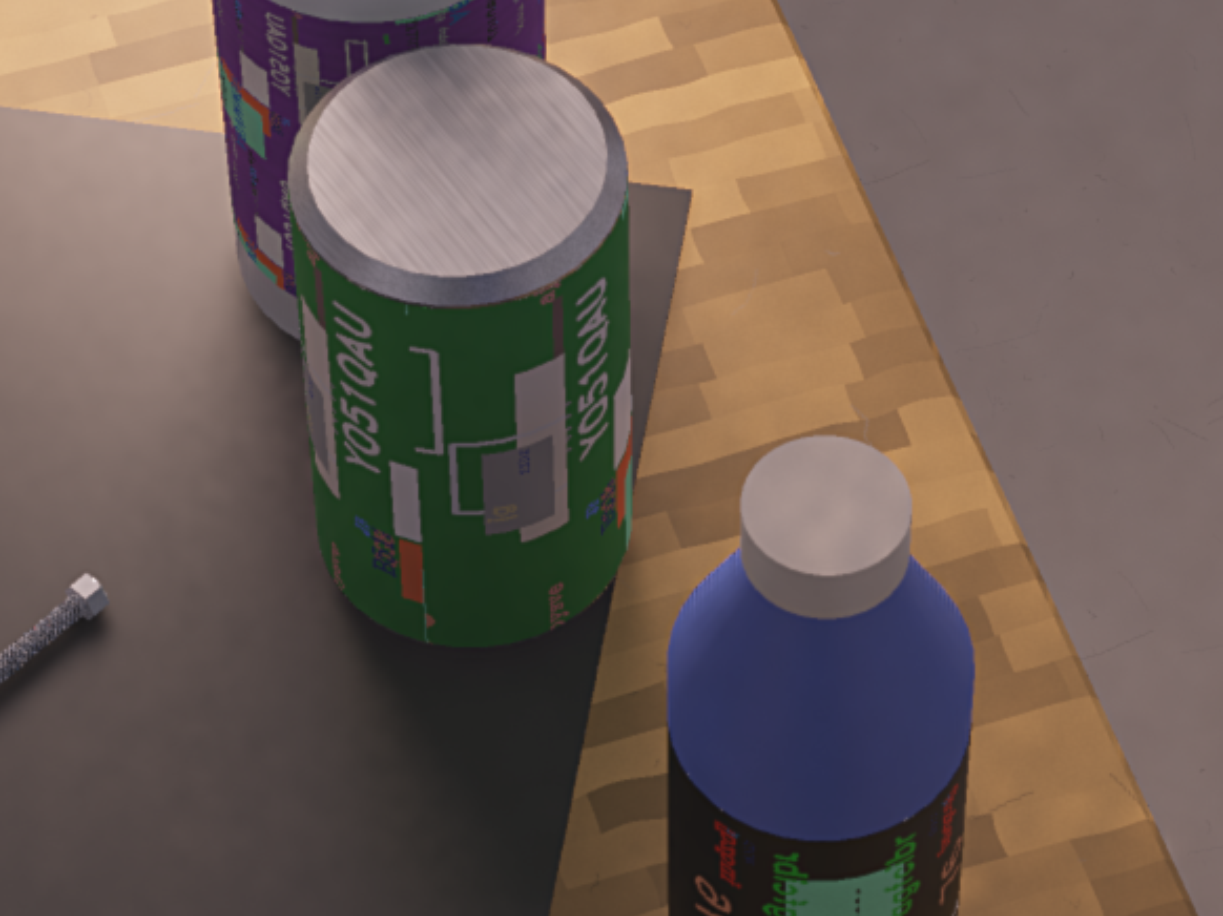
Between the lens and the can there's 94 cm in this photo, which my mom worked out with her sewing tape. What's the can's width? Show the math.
Depth ≈ 94.0 cm (as stated)
Endpoints: (300, 350), (628, 342)
Span in the image = √((628 - 300)² + (350 - 342)²) = 328 px
Focal length ≈ 5320 px
Actual span = depth · span in the image / focal length = 94.0 · 328 / 5320 = 5.8 cm
